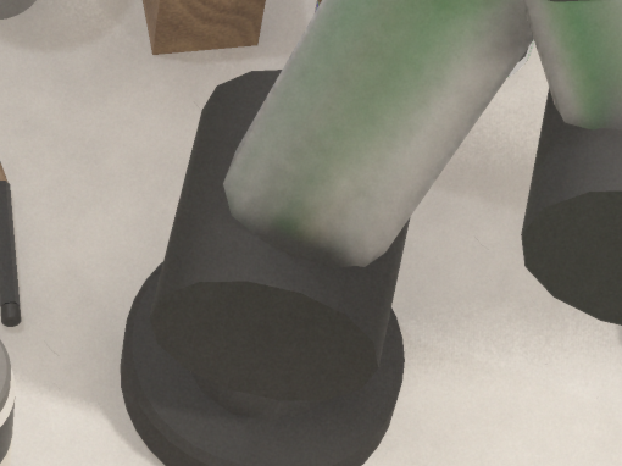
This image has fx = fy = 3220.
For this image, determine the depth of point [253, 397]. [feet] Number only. 5.1
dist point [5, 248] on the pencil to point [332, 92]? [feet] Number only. 1.1
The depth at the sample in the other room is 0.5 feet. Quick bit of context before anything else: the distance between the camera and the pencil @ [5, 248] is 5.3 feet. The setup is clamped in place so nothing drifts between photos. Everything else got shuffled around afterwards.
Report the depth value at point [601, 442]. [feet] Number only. 5.3
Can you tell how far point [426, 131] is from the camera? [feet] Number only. 4.3
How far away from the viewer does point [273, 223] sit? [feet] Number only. 4.6
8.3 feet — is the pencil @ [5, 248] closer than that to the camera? yes
